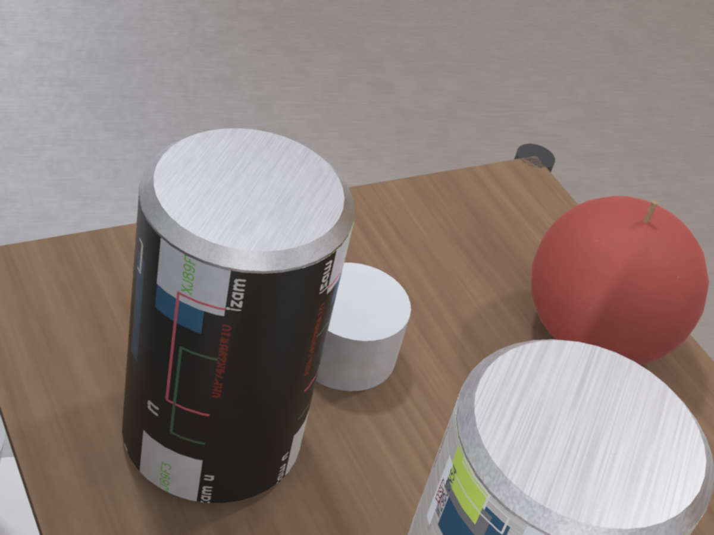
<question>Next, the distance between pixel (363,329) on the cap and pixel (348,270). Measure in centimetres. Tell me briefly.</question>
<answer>Just about 3.3 centimeters.</answer>
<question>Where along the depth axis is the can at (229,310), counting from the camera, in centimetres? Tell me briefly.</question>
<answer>About 34.1 centimeters from the camera.</answer>
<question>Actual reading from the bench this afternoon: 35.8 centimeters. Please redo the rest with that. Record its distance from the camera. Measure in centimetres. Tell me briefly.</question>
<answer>According to the information above, 35.8 centimeters.</answer>
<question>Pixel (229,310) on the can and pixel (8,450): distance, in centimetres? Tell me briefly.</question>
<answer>146.3 centimeters</answer>
